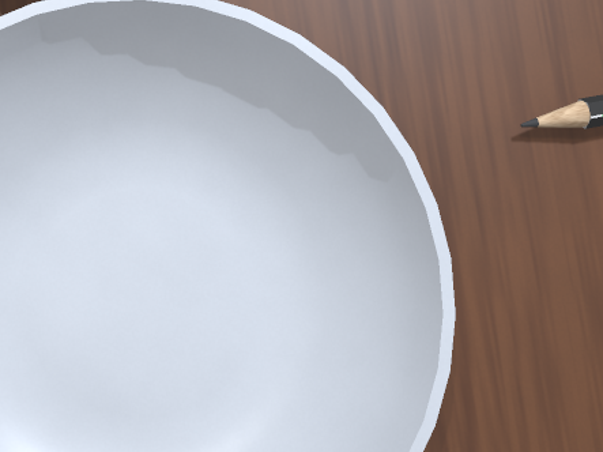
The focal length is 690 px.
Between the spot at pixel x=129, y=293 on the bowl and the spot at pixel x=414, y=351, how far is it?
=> 7.7 cm
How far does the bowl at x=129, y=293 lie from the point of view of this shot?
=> 18.9 cm
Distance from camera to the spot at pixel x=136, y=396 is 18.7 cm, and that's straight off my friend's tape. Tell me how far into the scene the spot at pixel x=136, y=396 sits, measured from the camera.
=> 18.7 cm
